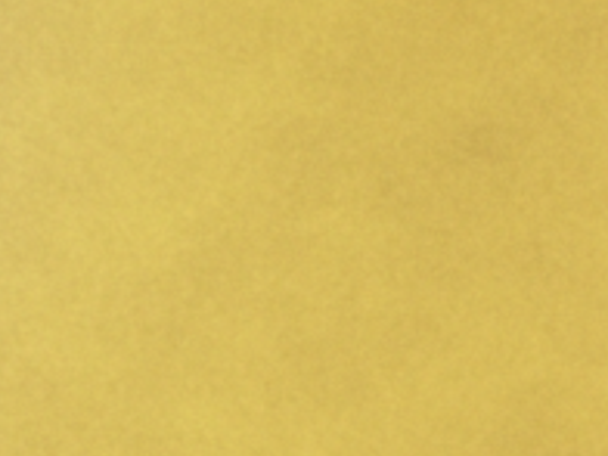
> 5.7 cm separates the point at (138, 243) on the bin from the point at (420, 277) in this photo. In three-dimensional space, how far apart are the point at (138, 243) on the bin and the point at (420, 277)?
5.7 cm.
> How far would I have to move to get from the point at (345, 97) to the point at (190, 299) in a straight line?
5.4 cm.
